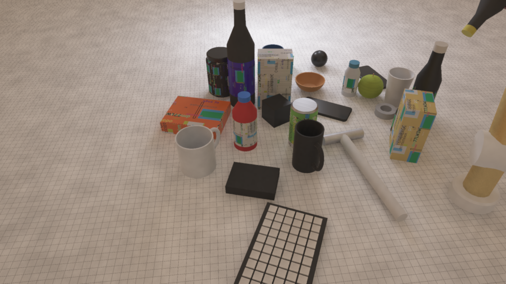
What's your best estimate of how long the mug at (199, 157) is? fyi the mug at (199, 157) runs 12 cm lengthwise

12 cm.

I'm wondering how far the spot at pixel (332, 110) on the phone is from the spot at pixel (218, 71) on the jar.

Roughly 34 cm.

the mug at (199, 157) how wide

Roughly 9 cm.

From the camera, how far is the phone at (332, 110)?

Roughly 98 cm.

